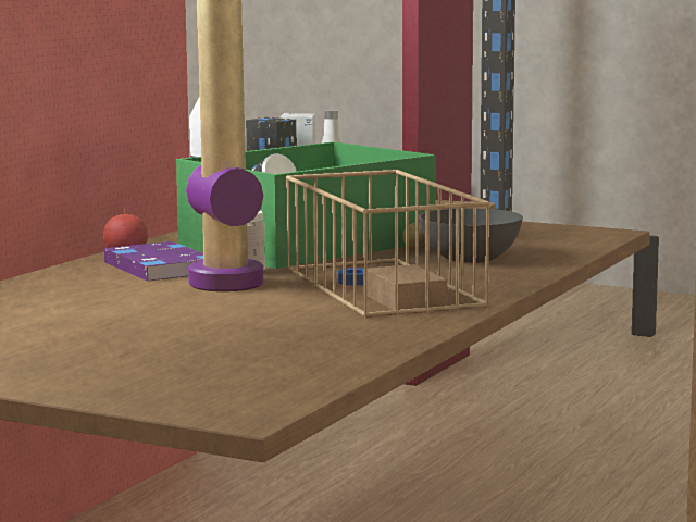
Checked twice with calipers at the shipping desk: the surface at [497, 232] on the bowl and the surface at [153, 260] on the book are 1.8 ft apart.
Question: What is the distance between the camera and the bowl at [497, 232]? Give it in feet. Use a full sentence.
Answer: The bowl at [497, 232] sits 8.3 ft from the camera.

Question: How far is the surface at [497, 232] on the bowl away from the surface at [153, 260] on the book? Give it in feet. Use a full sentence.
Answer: The surface at [497, 232] on the bowl and the surface at [153, 260] on the book are 1.8 ft apart.

